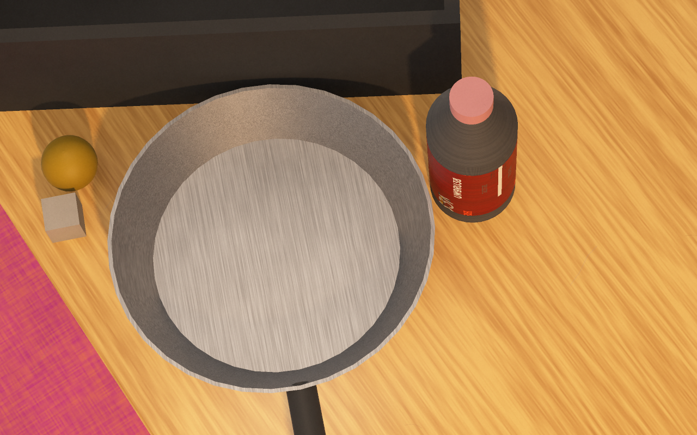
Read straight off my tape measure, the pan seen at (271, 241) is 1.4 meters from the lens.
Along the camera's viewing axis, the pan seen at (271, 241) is 1.4 meters out.
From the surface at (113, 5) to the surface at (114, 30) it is 0.14 meters.
